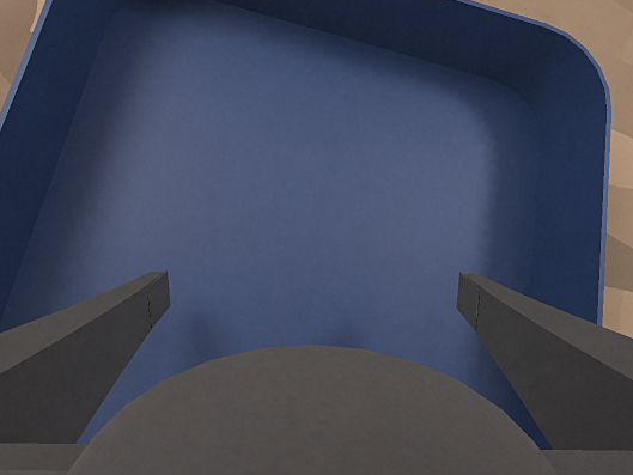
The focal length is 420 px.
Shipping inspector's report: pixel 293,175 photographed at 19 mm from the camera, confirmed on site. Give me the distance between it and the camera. Roughly 19.4 cm. The 19 mm figure must have the wrong number or unit.
